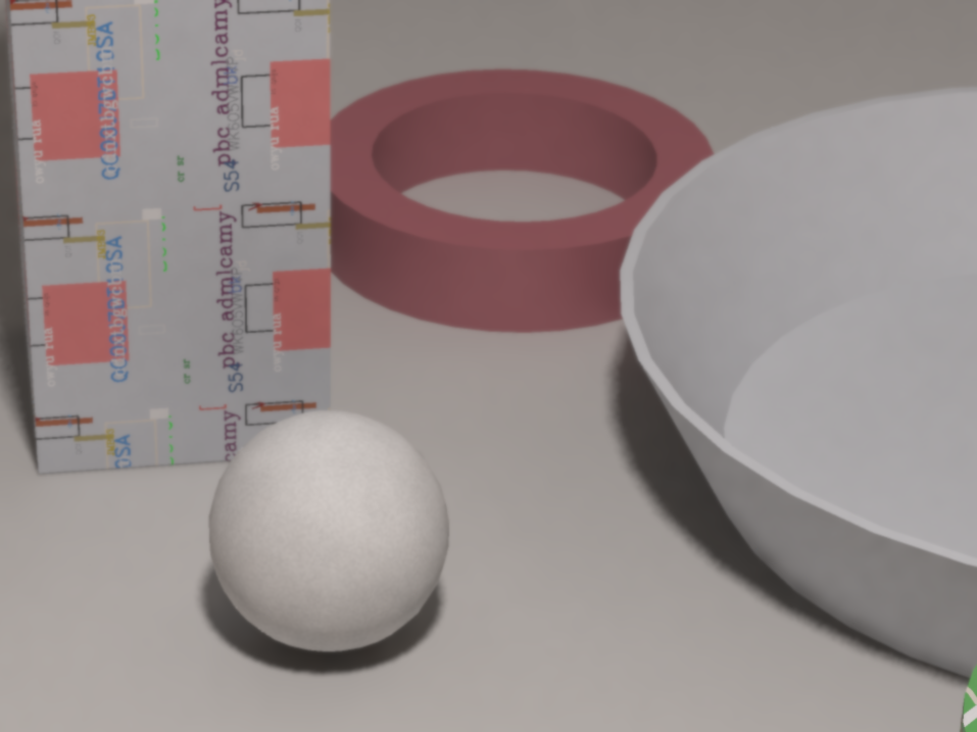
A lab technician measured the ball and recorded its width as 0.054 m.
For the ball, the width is 0.054 m.
